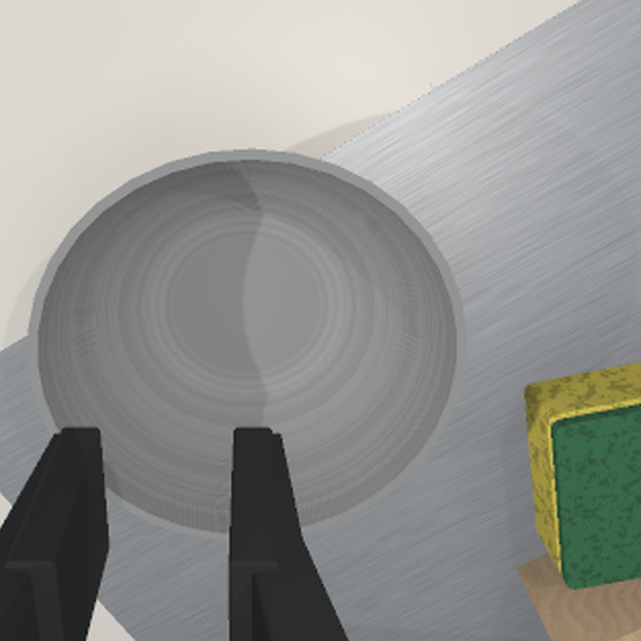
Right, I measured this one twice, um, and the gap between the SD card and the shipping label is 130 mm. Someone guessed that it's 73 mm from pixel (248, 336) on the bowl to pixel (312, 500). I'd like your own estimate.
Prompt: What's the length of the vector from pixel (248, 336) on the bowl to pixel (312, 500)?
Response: 61 mm

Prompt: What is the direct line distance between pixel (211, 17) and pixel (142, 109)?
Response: 37 mm

